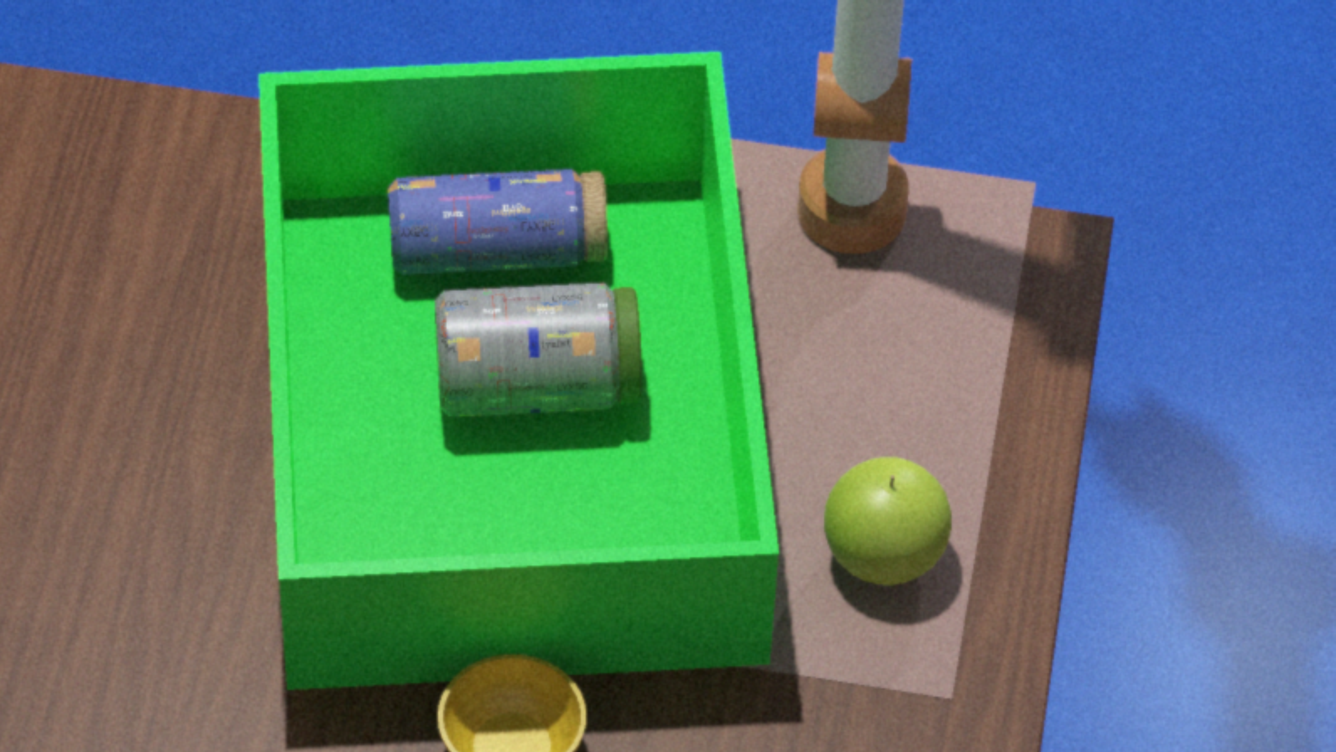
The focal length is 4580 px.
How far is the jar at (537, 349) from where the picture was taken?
approx. 2.9 m
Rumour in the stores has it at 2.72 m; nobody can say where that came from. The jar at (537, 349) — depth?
approx. 2.9 m
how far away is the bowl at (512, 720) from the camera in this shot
approx. 2.82 m
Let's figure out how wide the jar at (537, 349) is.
approx. 0.08 m
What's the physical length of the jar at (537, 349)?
approx. 0.13 m
